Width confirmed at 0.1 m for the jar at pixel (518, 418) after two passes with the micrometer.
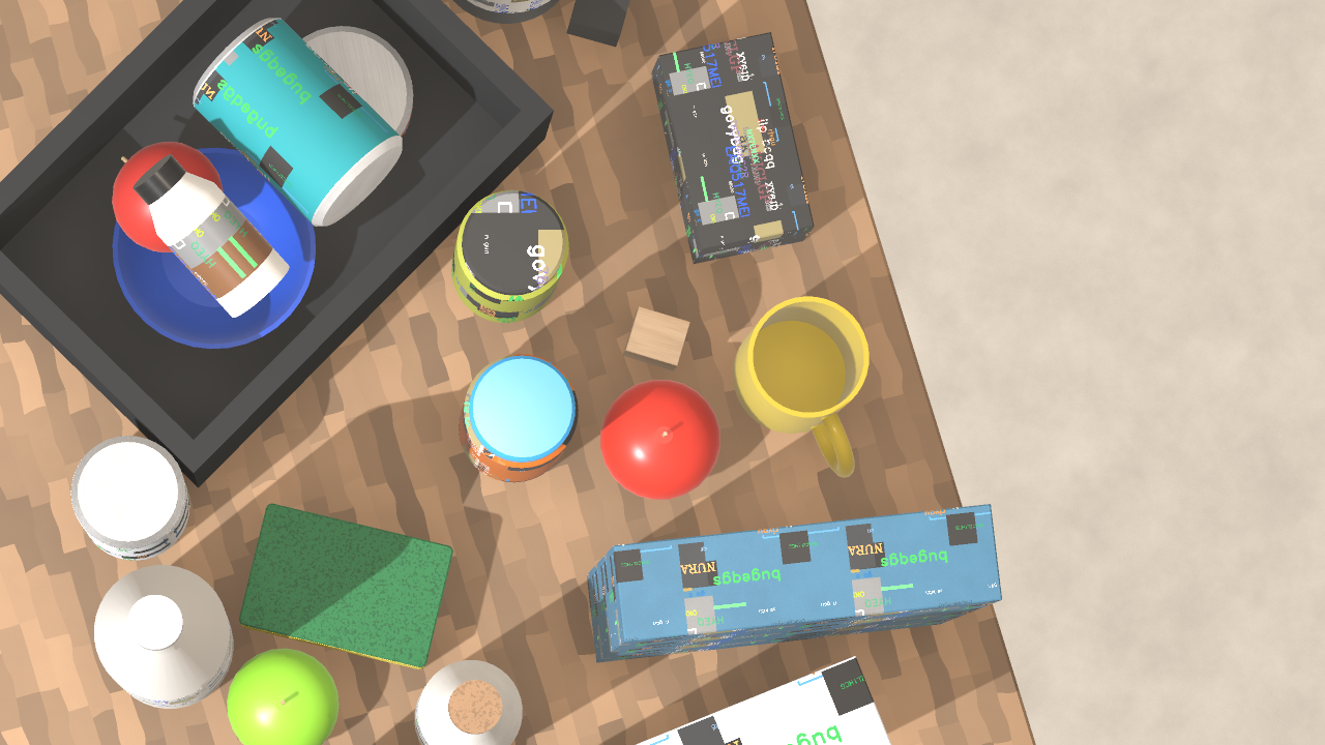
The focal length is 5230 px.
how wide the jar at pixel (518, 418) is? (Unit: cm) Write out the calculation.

True size = 10.0 cm, as given
So the width is 10.0 cm.
